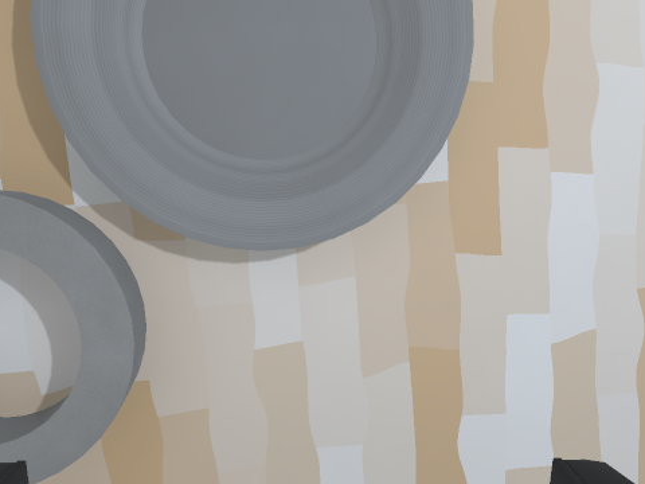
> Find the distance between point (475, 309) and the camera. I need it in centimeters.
22.7 cm
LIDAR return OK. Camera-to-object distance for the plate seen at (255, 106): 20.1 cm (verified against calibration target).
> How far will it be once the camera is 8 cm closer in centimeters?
12.1 cm
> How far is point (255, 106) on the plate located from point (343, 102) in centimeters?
3.7 cm
